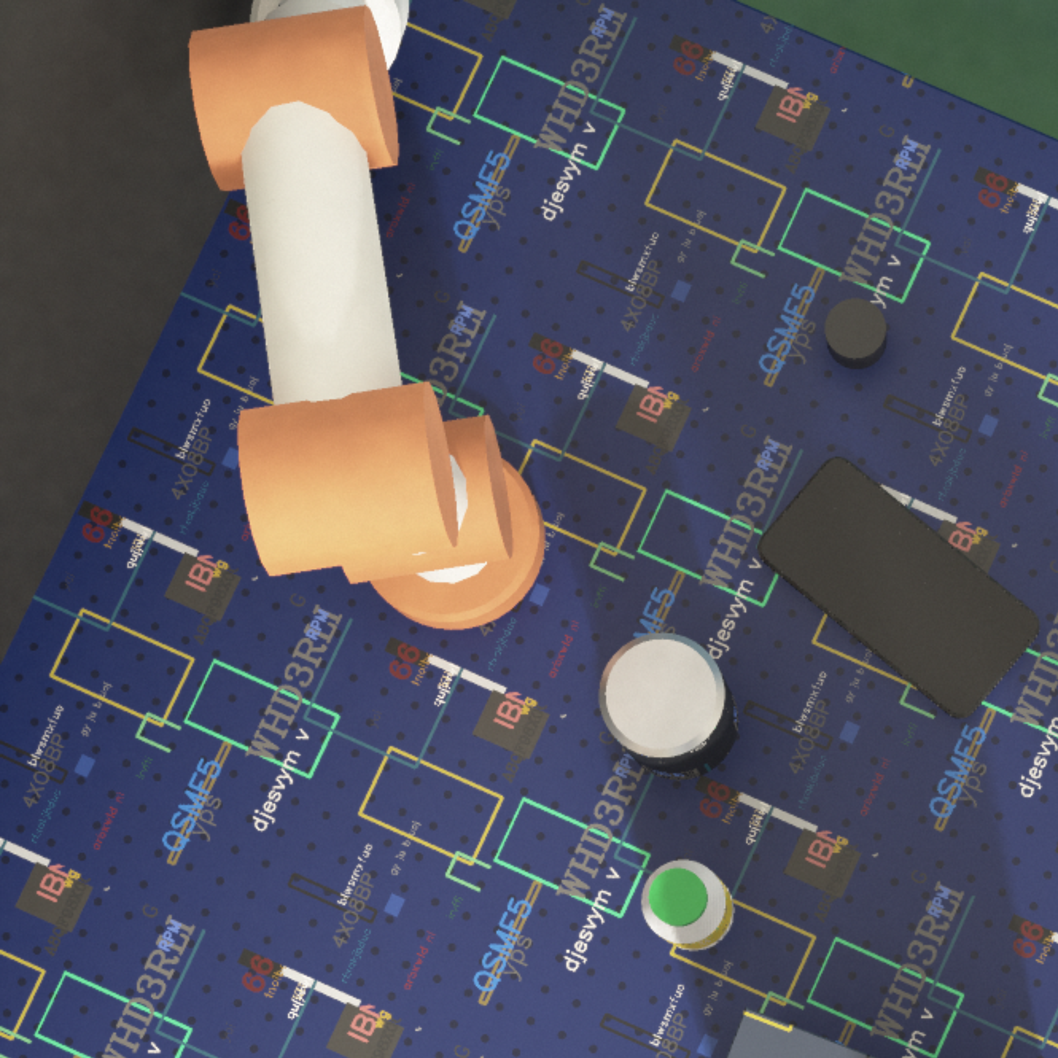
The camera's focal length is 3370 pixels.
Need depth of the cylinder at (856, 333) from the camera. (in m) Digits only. 1.88
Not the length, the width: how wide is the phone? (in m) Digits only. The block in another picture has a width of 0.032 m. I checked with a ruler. 0.07
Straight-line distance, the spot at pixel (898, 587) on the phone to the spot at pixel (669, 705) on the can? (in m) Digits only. 0.18
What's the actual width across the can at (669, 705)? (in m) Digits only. 0.06
